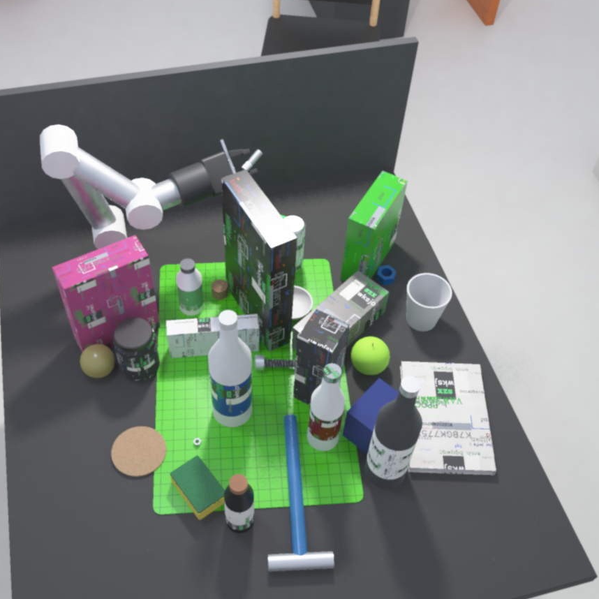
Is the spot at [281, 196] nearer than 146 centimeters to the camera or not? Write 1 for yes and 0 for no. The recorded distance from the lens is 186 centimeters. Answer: 0
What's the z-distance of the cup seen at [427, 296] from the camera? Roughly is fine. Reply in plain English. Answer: 164 centimeters from the camera.
